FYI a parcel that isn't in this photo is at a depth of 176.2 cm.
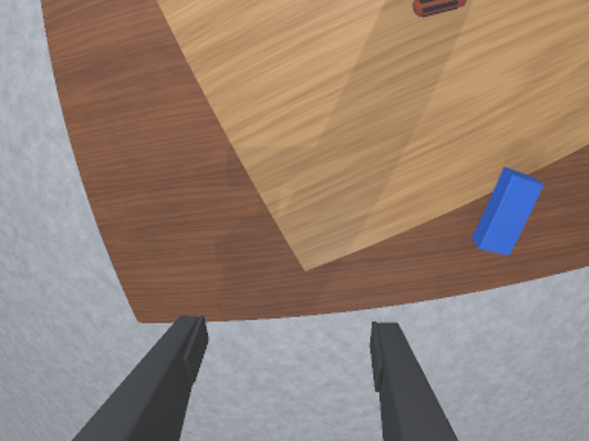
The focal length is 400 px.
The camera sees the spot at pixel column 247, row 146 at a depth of 38.2 cm.
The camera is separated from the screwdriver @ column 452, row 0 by 28.9 cm.
